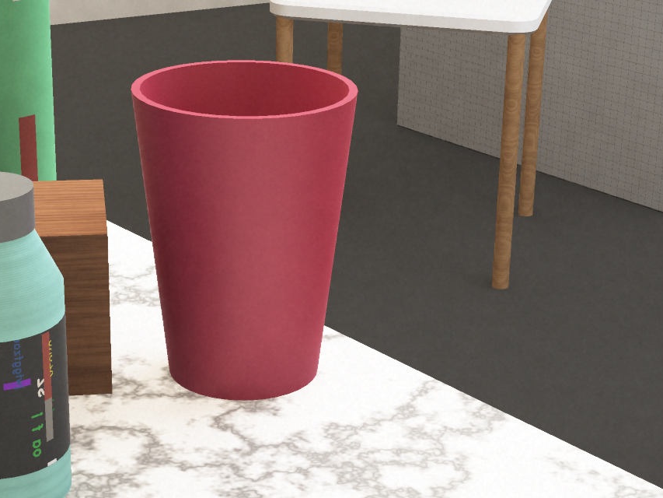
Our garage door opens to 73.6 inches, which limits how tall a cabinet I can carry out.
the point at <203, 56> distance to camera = 159.9 inches
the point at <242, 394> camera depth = 22.2 inches
